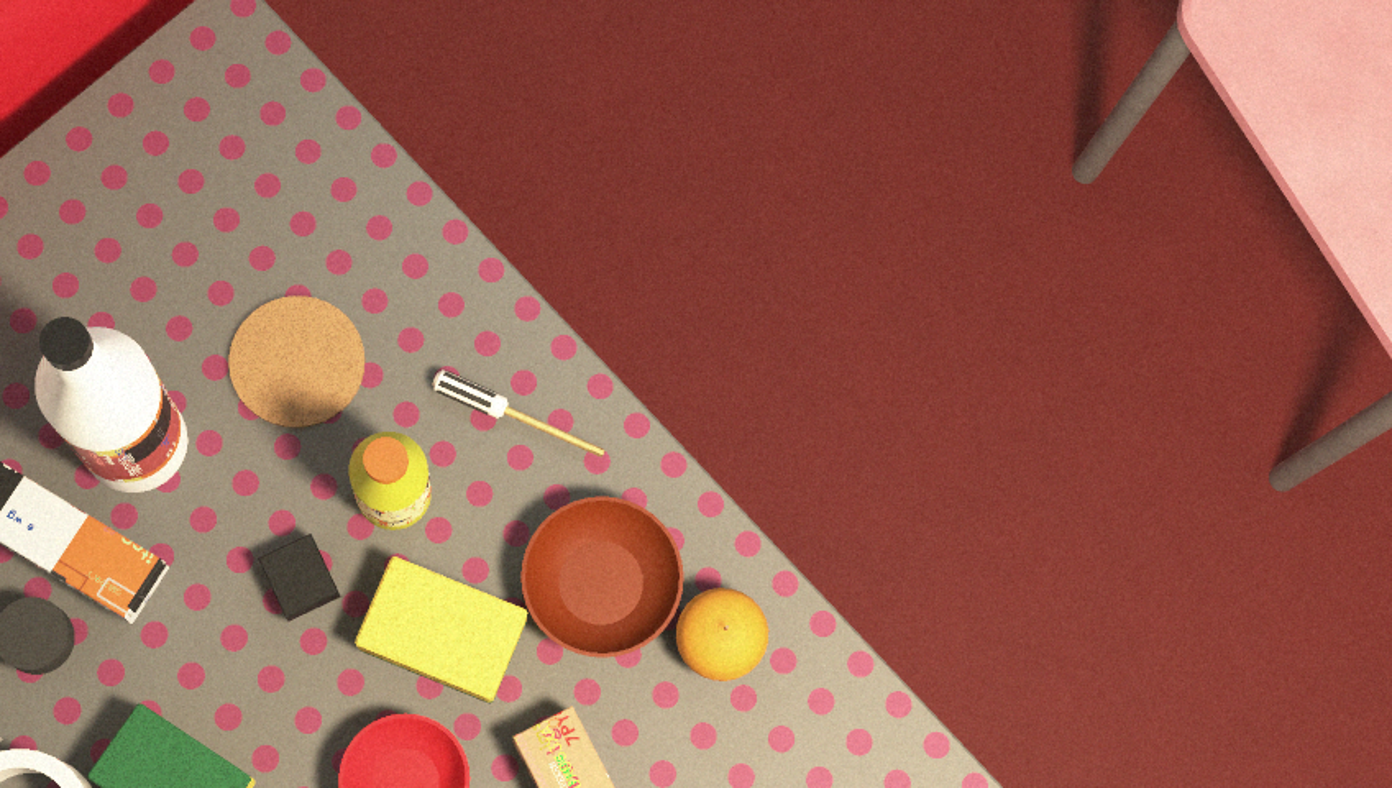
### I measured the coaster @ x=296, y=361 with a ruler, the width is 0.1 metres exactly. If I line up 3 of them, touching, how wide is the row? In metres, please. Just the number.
0.3

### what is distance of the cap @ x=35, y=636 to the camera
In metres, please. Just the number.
1.81

